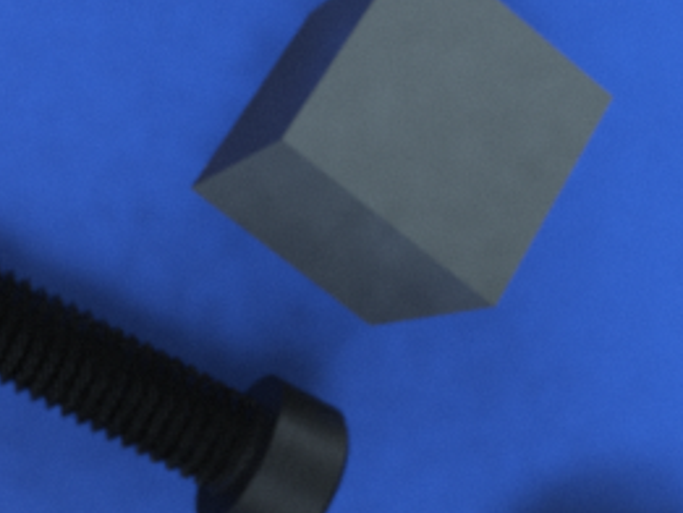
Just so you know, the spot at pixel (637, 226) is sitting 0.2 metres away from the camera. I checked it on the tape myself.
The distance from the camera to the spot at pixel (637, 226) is 0.2 metres.
